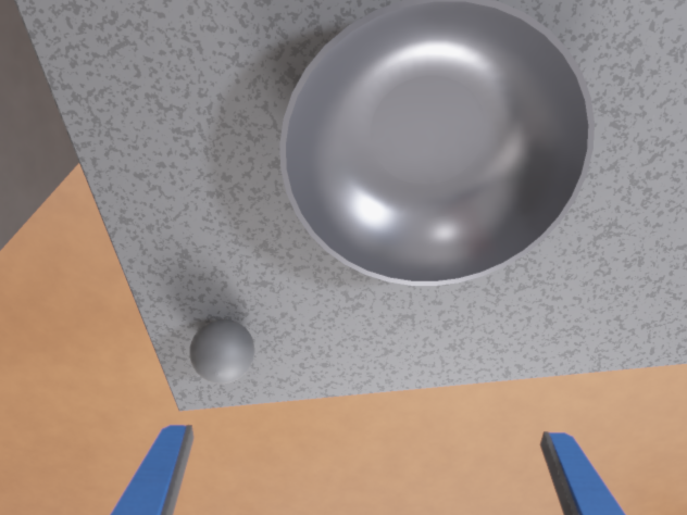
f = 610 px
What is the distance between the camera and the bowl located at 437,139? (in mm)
343 millimeters

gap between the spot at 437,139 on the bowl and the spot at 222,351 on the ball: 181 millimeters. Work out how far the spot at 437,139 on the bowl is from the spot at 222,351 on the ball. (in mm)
181 millimeters

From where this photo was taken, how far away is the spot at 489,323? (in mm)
408 millimeters

